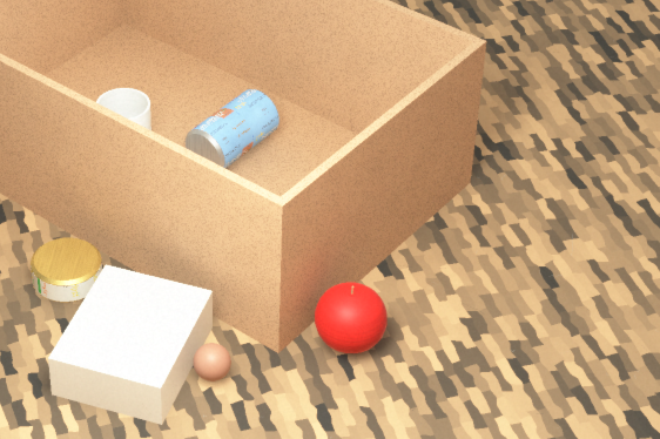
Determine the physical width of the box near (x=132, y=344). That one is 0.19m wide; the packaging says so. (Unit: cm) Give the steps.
True size = 19.0 cm (as stated)
So the width is 19.0 cm.
